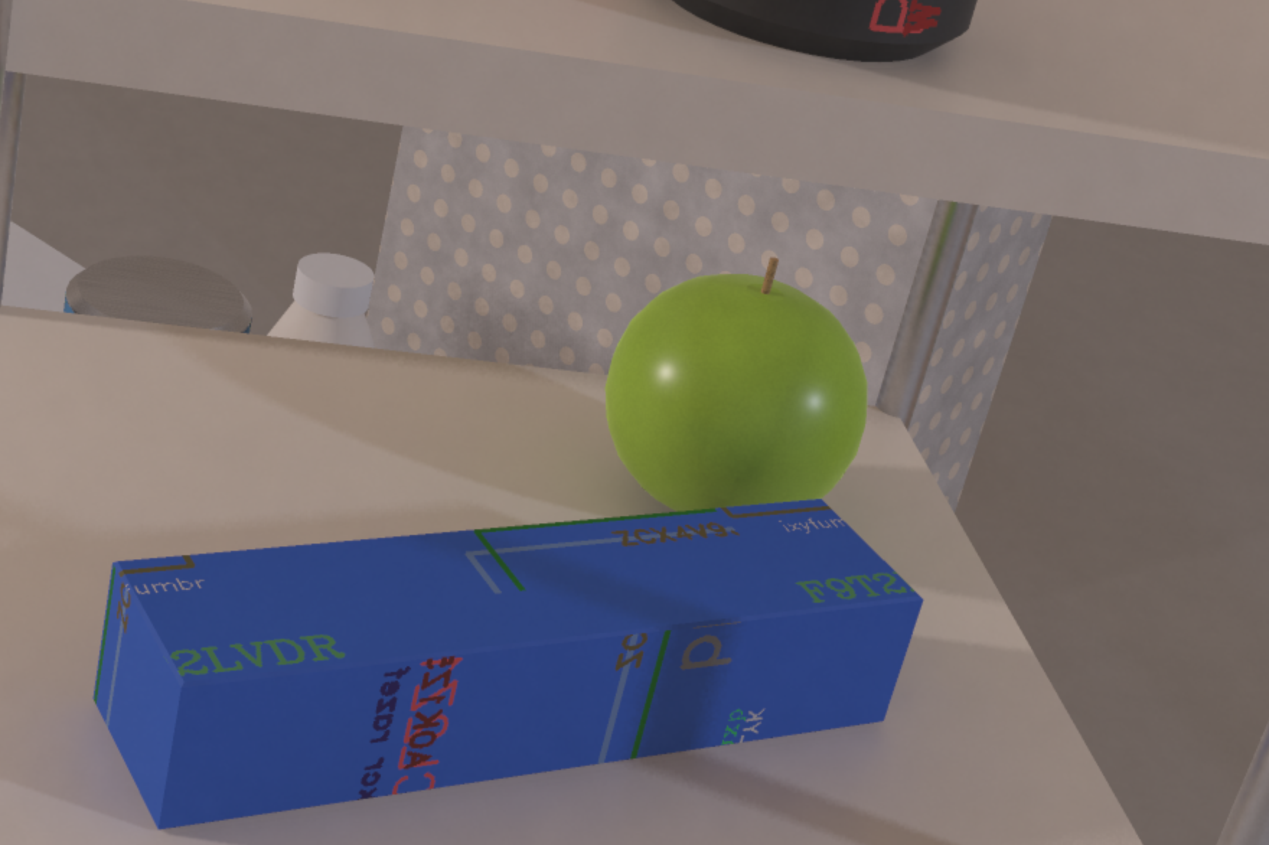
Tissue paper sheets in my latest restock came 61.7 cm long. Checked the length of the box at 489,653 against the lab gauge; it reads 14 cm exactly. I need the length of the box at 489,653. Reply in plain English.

According to the information above, 14 cm.

